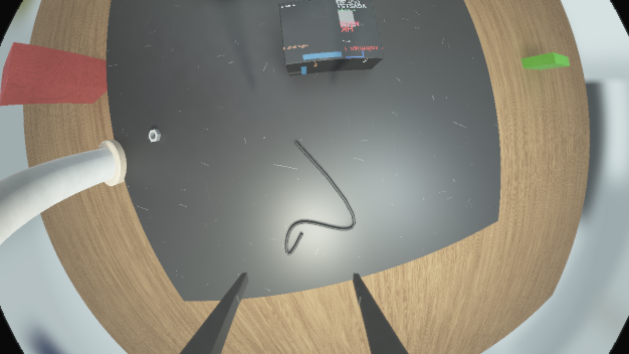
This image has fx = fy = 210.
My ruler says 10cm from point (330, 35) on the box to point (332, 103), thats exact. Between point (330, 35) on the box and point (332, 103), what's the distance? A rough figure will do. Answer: 10cm
